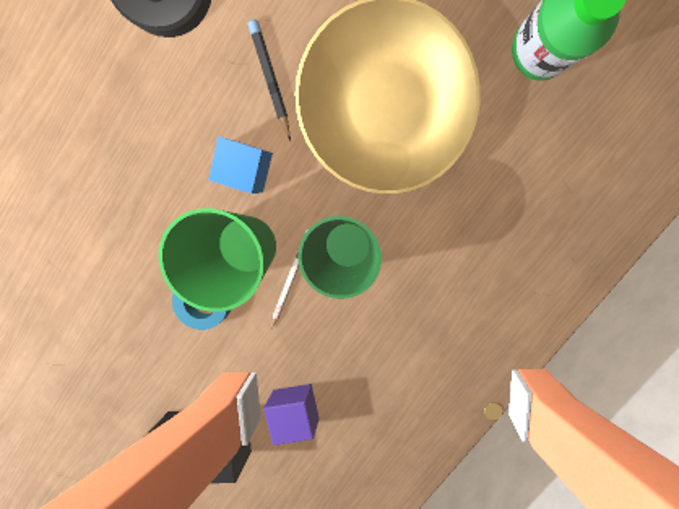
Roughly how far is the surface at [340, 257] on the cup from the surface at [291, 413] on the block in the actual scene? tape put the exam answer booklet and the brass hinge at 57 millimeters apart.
167 millimeters

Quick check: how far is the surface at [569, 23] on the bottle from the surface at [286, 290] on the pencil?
335 millimeters

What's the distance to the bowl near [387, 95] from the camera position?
427 millimeters

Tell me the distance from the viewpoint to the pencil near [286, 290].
465 millimeters

